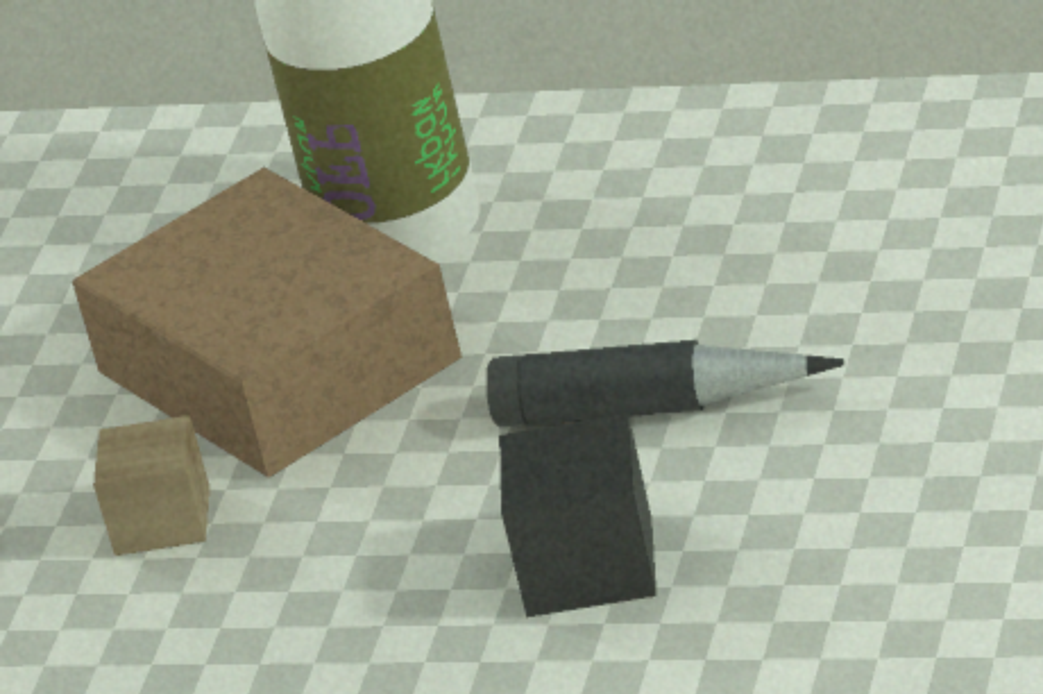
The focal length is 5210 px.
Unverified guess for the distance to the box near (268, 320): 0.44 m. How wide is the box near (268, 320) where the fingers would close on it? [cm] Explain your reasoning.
Distance from the camera ≈ 134.7 cm
Edge pixels: (140, 396), (397, 242)
Apparent size = sqrt((397 - 140)^2 + (396 - 242)^2) = 300 px
Actual size = distance from the camera * apparent size / focal length = 134.7 * 300 / 5210 = 7.8 cm
